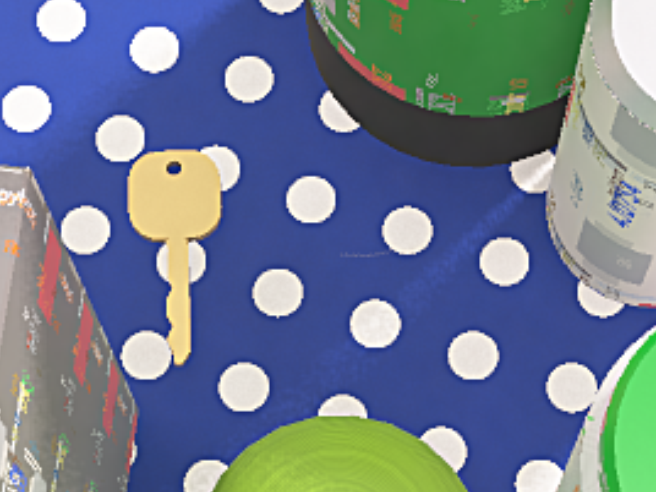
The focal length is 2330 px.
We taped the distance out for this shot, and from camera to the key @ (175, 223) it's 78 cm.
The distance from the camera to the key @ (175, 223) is 78 cm.
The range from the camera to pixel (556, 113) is 75.6 cm.
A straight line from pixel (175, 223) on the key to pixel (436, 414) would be 10.8 cm long.
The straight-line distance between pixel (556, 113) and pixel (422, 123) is 4.4 cm.
